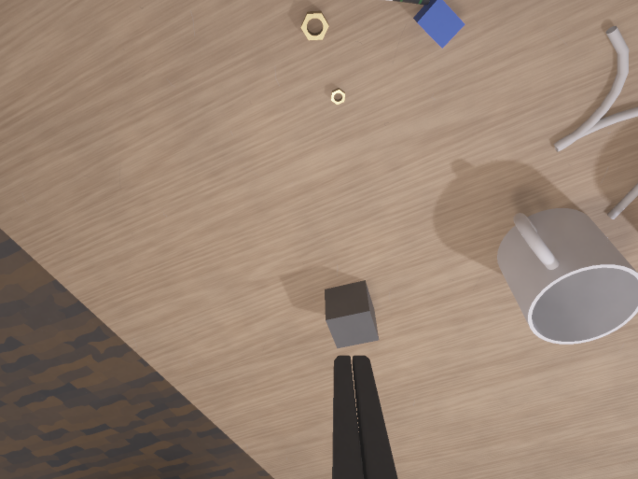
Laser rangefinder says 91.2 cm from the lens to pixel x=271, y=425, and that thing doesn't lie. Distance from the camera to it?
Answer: 91.2 cm.
